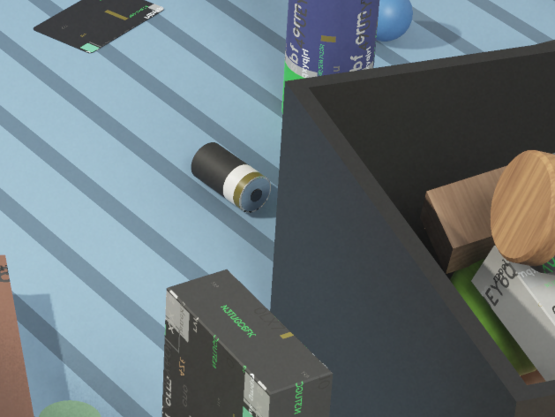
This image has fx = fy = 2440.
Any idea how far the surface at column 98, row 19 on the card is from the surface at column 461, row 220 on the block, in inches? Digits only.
20.1
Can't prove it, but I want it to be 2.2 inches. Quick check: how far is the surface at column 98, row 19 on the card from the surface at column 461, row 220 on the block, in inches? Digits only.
20.1
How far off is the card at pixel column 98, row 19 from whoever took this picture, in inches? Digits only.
68.7
